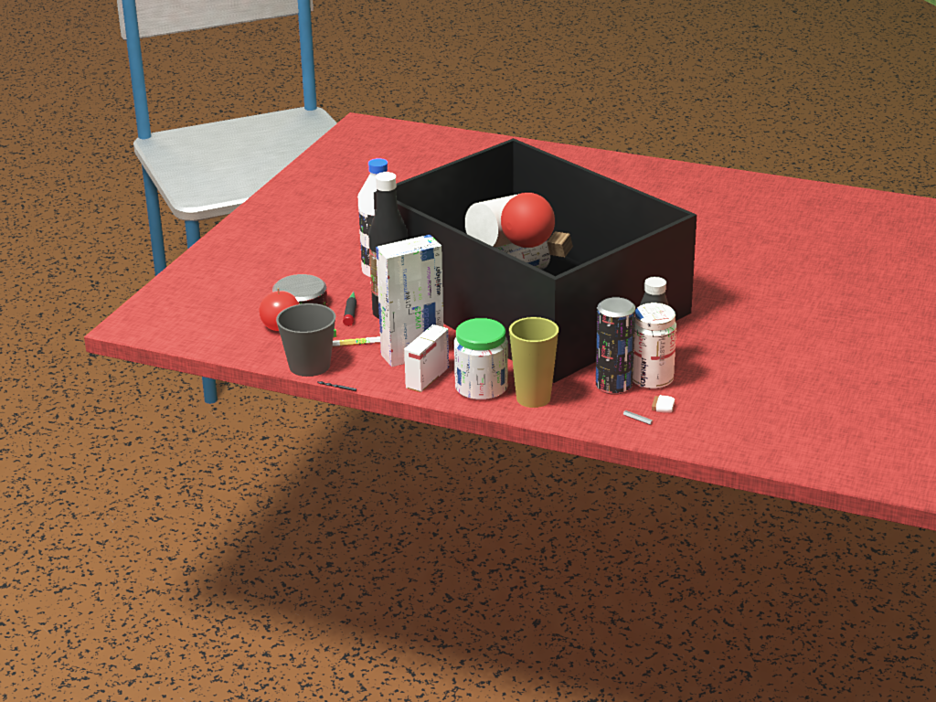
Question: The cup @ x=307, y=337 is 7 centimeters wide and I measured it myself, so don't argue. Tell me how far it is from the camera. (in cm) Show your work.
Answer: Physical span ≈ 7.0 cm (your figure)
Opposite edges: (281, 340), (332, 340)
Span in pixels = 332 - 281 = 51 px
Focal length ≈ 1710 px
Depth = focal length × physical span / span in pixels = 1710 × 7.0 / 51 = 234.7 cm
